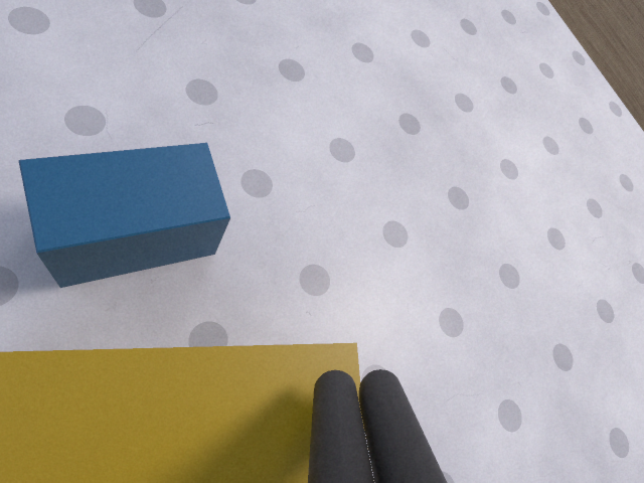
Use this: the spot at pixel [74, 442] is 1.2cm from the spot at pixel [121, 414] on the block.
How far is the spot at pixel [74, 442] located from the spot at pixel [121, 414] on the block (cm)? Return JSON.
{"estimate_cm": 1.2}
